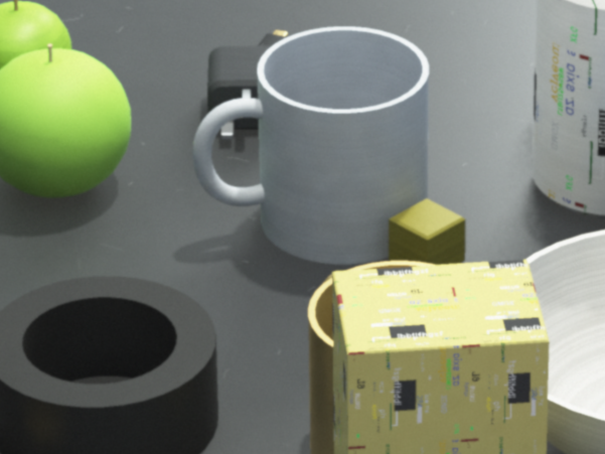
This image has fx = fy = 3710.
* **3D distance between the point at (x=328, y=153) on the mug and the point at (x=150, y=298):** 0.14 meters
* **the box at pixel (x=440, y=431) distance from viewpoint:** 1.63 meters
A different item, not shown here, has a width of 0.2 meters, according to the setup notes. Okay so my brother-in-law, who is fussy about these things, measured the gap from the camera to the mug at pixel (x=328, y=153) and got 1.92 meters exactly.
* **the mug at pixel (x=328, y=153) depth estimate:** 1.92 meters
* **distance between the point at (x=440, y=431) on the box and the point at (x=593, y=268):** 0.25 meters
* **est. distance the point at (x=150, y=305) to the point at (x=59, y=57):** 0.21 meters
